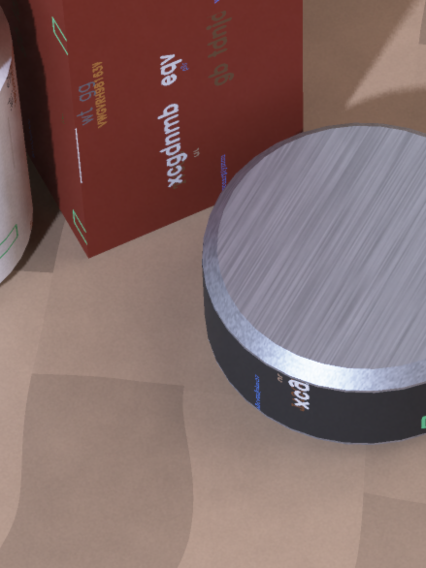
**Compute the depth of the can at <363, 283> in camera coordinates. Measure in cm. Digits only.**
84.7

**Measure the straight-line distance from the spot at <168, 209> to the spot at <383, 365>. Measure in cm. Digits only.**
9.3

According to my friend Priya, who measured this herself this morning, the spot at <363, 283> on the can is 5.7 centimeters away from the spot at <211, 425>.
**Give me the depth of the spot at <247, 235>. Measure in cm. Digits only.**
85

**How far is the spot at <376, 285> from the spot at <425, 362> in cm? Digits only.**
2.6

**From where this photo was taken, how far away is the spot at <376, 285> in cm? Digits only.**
84.1

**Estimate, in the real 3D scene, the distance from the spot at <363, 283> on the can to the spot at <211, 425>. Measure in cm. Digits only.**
5.7

